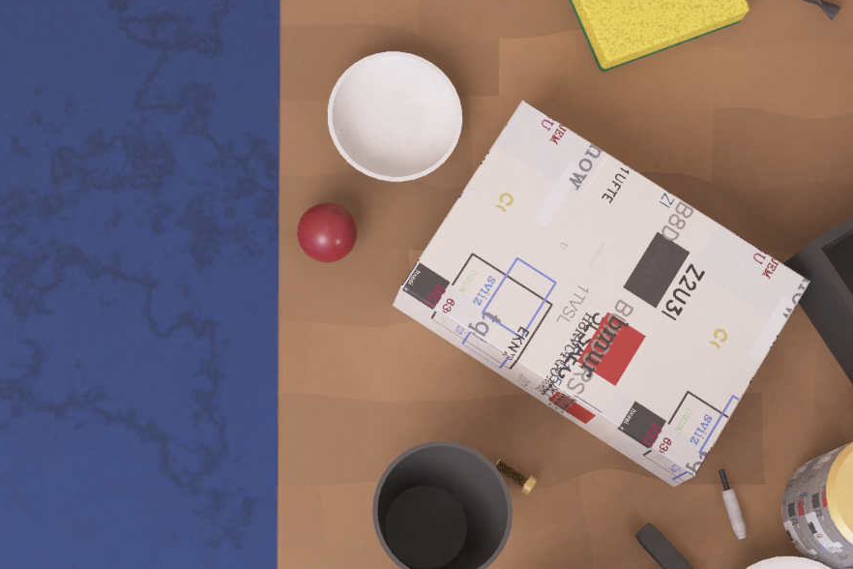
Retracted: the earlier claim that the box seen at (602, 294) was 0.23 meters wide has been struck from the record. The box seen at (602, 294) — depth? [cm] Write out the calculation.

Physical span ≈ 21.7 cm
Opposite edges: (455, 203), (747, 387)
Span in pixels = √((747 − 455)² + (387 − 203)²) = 345 px
Focal length ≈ 2070 px
Distance from the camera = focal length × physical span / span in pixels = 2070 × 21.7 / 345 = 130.2 cm
